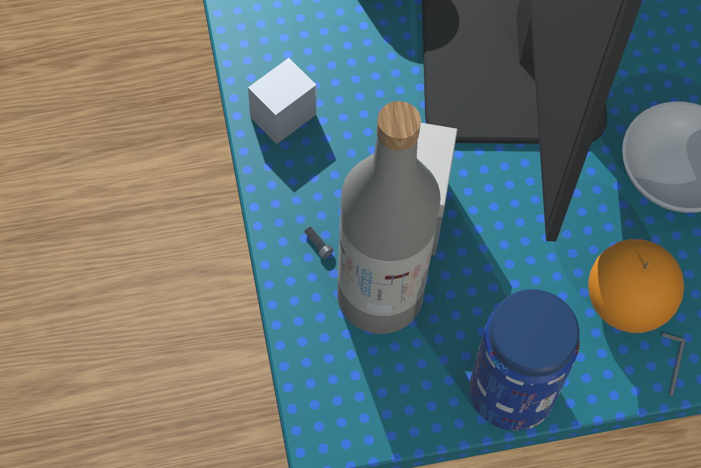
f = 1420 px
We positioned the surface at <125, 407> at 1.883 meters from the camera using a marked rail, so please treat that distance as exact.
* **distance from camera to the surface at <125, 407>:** 1.883 meters
